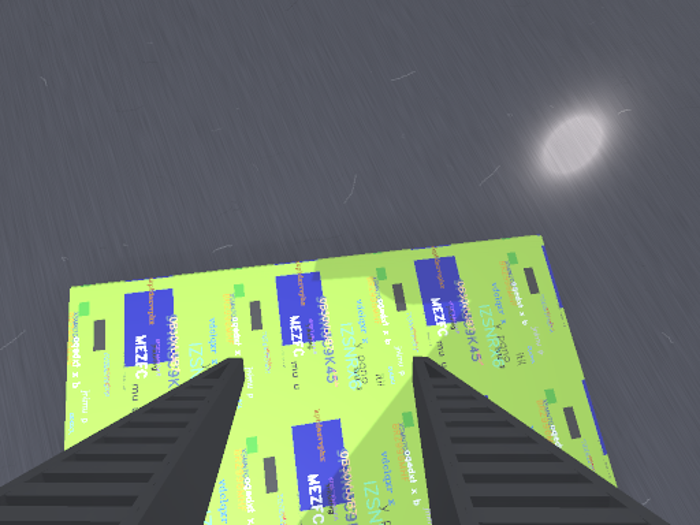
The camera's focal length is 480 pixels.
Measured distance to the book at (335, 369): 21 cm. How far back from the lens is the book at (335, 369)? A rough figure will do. 21 cm
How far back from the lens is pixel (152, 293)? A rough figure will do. 21 cm
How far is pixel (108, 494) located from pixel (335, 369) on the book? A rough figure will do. 14 cm
